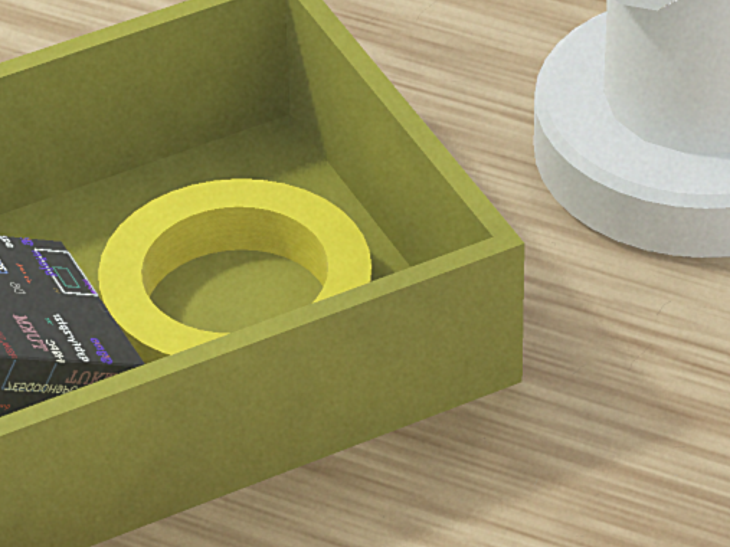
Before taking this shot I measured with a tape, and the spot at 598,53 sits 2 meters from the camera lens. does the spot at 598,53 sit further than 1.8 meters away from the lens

Yes.

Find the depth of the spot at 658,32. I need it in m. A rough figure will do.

1.9 meters.

